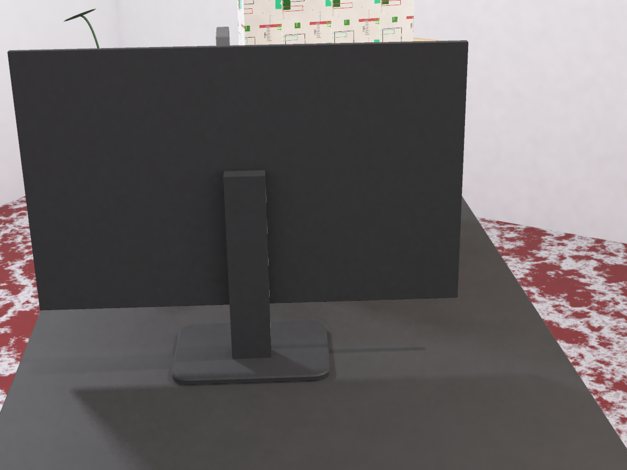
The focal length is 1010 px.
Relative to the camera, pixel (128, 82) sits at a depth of 1.3 m.
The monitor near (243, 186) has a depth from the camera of 1.3 m.
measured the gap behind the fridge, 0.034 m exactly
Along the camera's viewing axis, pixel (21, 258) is 4.2 m out.
